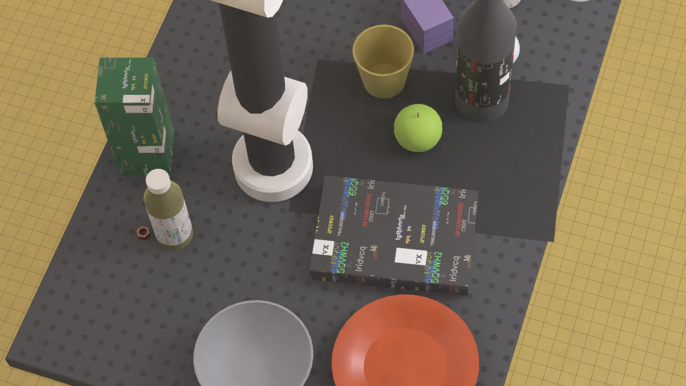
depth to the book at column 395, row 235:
2.02 m
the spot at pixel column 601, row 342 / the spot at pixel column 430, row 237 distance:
1.06 m
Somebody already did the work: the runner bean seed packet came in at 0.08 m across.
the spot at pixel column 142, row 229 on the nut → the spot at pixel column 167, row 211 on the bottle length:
0.12 m
